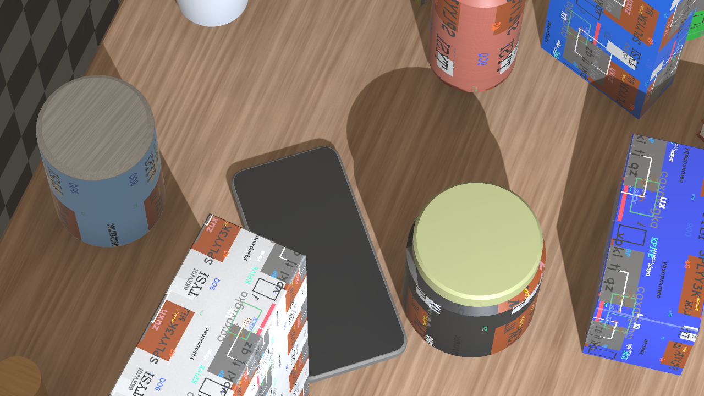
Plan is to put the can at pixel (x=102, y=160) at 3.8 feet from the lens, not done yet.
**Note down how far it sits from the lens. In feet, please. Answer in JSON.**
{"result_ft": 4.3}

